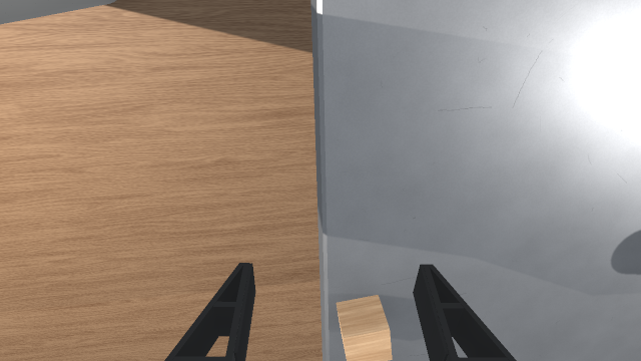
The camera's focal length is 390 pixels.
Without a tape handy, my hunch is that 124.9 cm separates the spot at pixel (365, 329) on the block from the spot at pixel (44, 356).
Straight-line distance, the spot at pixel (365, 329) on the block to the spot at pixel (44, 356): 127.6 cm.
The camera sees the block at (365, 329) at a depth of 21.1 cm.
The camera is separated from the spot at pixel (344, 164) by 18.8 cm.
